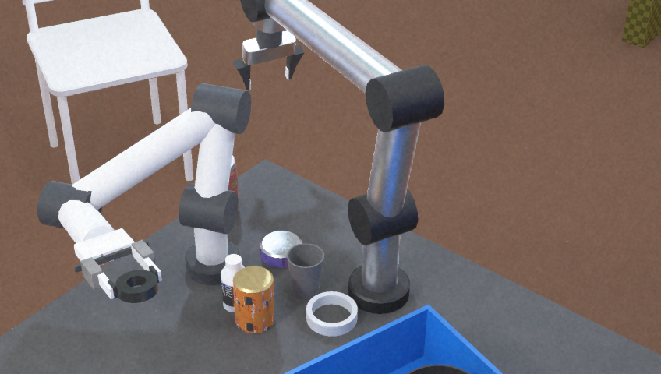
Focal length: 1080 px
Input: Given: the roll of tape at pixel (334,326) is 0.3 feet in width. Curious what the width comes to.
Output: 0.3 feet.
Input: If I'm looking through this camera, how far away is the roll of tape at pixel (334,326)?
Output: 6.3 feet.
